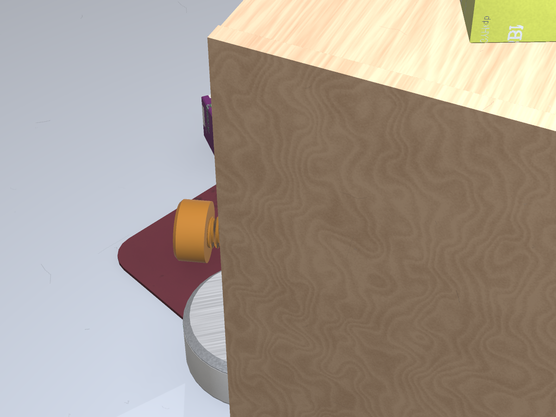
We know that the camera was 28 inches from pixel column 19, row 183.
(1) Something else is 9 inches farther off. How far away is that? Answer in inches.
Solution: 37
